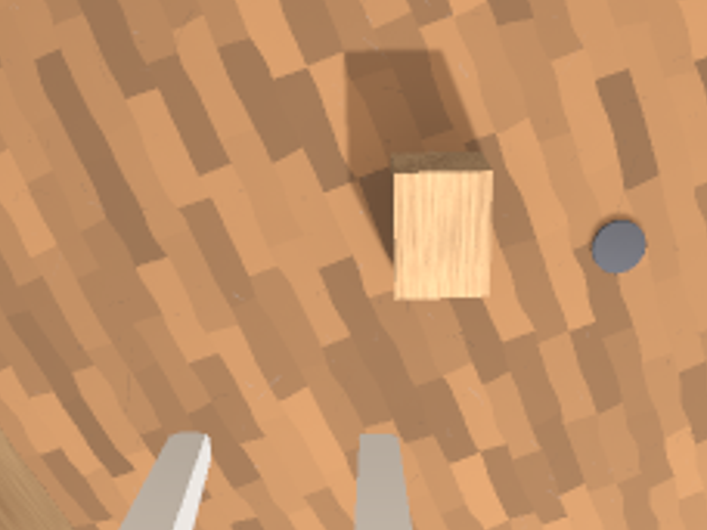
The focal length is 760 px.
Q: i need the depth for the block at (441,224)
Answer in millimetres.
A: 275 mm
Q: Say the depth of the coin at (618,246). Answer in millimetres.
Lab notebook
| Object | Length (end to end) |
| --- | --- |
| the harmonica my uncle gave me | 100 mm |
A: 305 mm
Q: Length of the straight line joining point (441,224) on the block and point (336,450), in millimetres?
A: 134 mm
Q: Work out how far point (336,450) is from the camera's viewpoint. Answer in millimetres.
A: 350 mm
